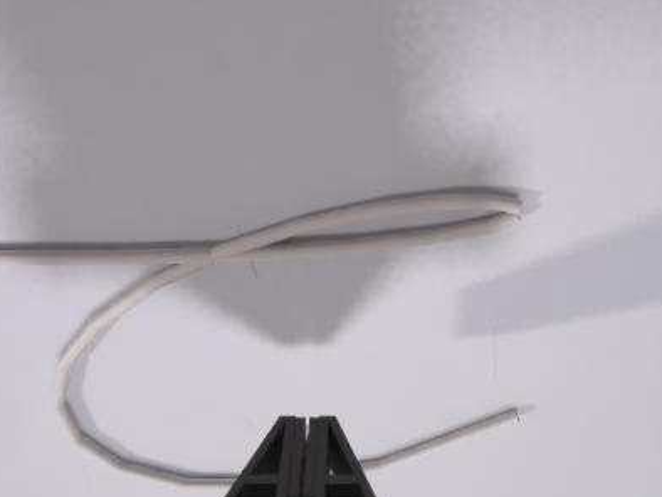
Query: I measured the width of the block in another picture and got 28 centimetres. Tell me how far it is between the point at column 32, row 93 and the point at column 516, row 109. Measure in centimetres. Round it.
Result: 9
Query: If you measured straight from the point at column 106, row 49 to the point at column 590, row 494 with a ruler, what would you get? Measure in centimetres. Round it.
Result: 16
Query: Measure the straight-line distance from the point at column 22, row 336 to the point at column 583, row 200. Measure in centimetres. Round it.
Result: 12
